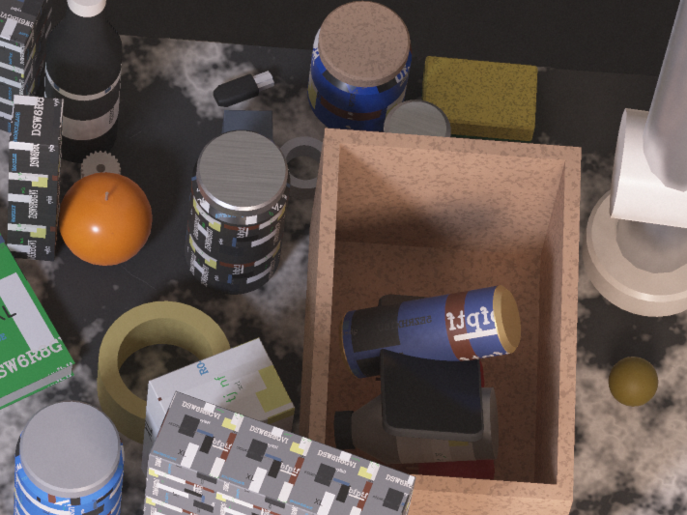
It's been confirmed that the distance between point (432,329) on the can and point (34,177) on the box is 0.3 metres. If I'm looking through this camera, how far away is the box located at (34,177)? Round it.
It's 3.1 metres away.
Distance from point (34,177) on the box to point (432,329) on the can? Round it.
That's given as 0.3 metres.
